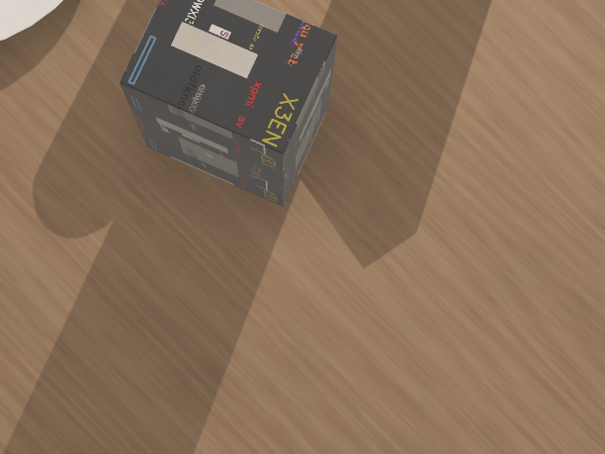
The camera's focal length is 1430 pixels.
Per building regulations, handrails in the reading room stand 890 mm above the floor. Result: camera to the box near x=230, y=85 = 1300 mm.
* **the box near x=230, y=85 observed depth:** 1300 mm
